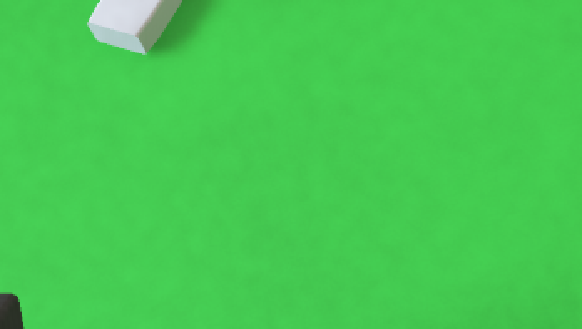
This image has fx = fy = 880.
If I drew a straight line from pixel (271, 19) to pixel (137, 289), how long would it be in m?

0.082 m

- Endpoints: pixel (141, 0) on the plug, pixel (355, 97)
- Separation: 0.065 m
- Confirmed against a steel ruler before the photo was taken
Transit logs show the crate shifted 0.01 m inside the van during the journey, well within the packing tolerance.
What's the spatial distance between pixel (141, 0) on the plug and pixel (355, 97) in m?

0.065 m

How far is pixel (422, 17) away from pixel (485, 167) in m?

0.049 m

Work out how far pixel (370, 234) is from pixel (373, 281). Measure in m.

0.012 m

